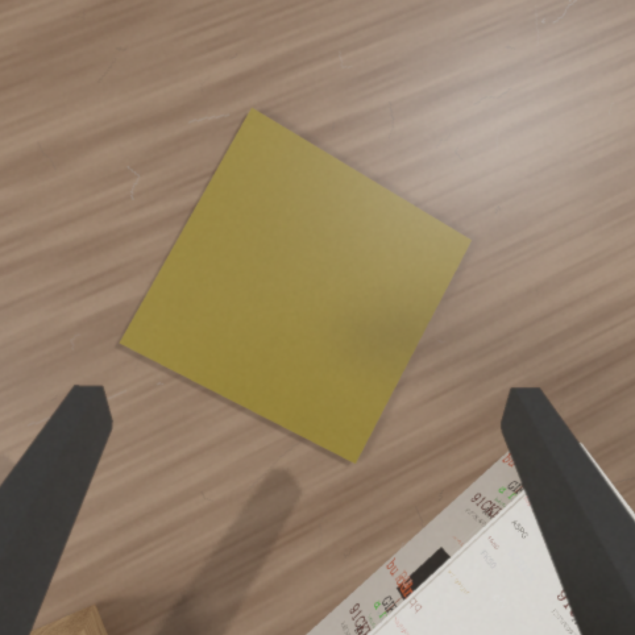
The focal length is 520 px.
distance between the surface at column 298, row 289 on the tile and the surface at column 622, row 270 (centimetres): 12.7
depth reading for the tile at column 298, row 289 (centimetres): 17.7
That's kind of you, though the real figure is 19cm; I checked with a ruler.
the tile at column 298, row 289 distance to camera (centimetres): 19
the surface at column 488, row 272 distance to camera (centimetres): 20.6
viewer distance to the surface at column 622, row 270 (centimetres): 21.7
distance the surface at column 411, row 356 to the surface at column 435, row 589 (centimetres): 8.1
